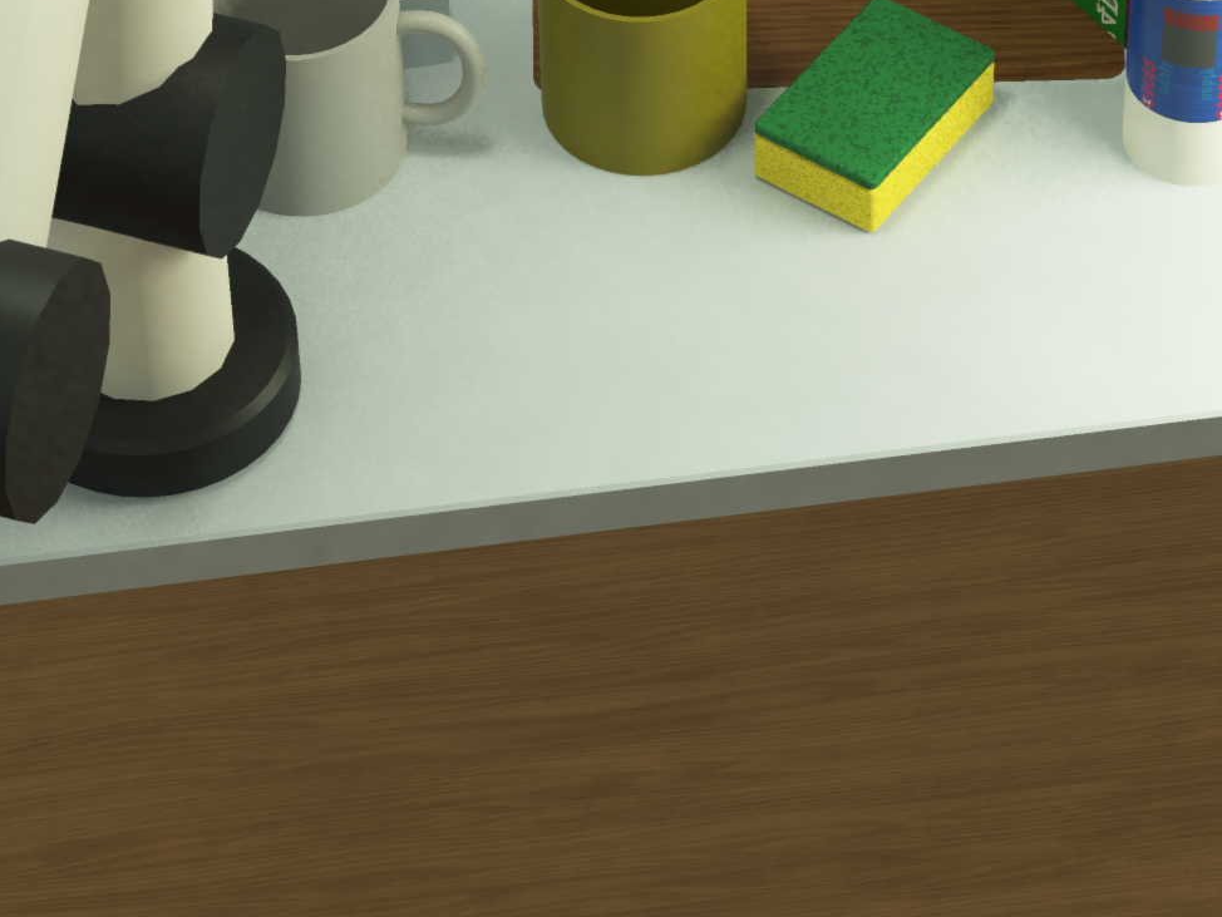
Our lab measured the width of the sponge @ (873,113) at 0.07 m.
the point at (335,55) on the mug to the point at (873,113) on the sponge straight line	0.24 m
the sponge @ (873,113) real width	0.07 m
